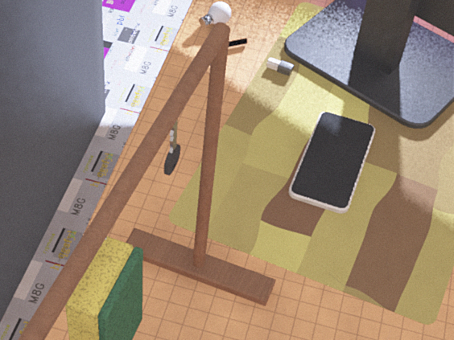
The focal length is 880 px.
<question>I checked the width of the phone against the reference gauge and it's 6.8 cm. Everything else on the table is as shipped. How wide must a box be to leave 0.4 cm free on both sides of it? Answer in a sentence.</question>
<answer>That comes to 7.6 cm.</answer>
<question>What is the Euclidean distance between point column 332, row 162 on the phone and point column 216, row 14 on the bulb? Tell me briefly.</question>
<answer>Straight line: 27.3 cm.</answer>
